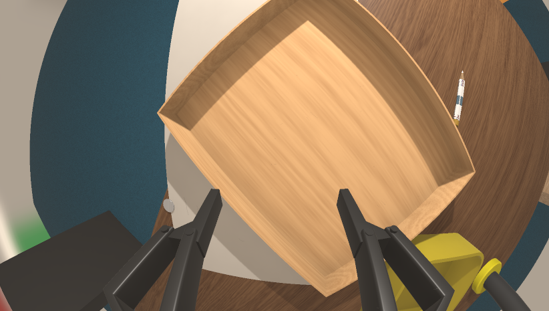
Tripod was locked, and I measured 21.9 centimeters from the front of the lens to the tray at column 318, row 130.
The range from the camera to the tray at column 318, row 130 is 21.9 centimeters.
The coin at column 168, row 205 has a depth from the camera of 26.5 centimeters.
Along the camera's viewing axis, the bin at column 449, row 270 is 20.9 centimeters out.
